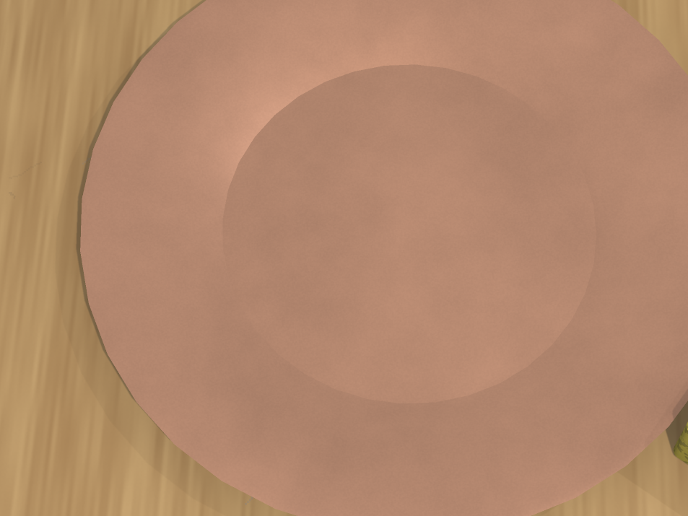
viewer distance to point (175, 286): 648 millimetres.
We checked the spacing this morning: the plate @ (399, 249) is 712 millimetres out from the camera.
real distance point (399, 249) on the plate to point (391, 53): 95 millimetres.
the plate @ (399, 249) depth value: 712 millimetres.
